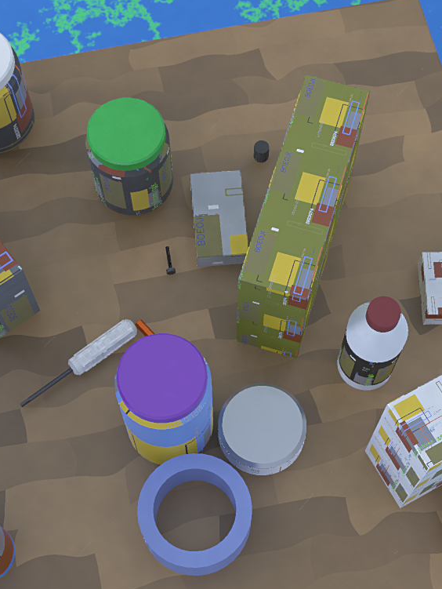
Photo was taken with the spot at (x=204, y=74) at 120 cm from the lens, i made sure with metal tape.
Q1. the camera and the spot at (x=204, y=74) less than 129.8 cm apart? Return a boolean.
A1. True

